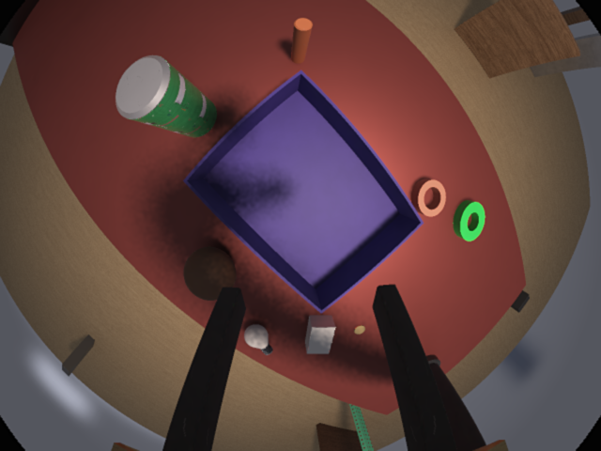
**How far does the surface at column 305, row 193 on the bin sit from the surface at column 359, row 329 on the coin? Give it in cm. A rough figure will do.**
24 cm

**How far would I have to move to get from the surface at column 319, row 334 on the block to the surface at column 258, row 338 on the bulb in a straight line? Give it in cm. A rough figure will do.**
9 cm

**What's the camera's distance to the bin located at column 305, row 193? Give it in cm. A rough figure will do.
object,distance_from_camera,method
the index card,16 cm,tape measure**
27 cm

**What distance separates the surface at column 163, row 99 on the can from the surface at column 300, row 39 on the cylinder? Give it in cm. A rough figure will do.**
15 cm

